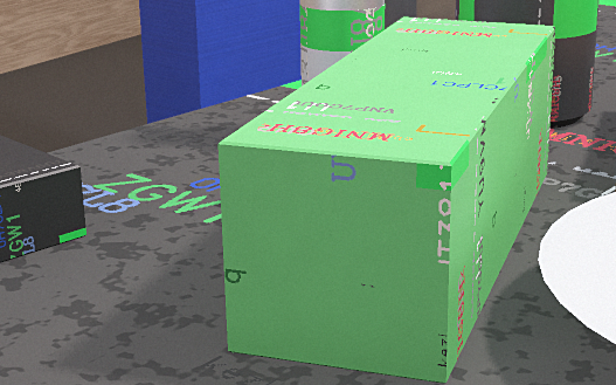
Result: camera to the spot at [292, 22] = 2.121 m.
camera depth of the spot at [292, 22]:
2.121 m.
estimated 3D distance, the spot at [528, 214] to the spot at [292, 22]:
1.658 m.
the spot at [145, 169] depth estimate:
0.573 m.
